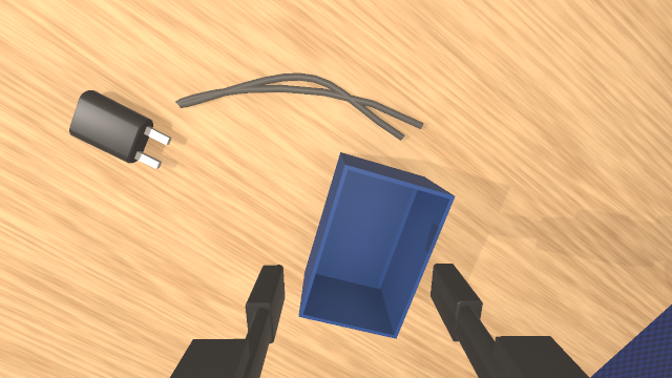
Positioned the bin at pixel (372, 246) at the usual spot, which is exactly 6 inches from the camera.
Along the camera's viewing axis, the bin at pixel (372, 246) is 6 inches out.
